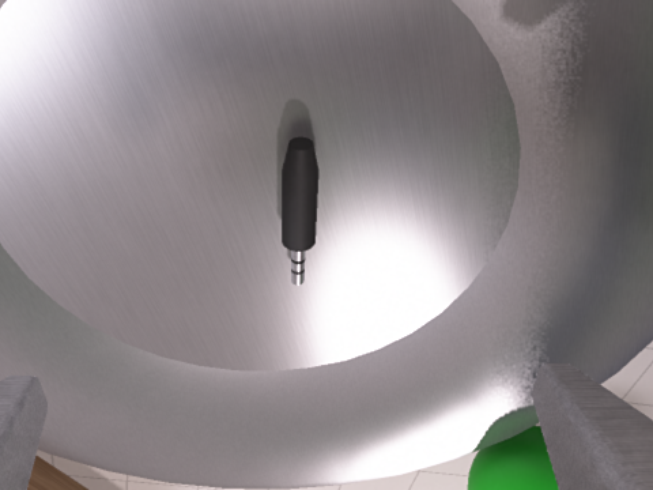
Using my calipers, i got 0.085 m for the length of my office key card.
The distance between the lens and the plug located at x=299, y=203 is 0.15 m.
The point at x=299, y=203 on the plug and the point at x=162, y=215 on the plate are 0.036 m apart.
